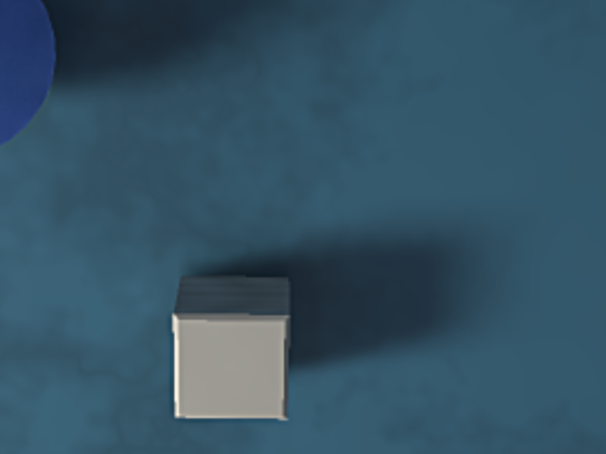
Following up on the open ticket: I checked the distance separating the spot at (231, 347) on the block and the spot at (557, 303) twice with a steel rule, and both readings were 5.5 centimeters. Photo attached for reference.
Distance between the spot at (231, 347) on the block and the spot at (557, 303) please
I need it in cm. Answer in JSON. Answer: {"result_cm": 5.5}
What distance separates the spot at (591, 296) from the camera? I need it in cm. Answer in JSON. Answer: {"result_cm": 21.4}
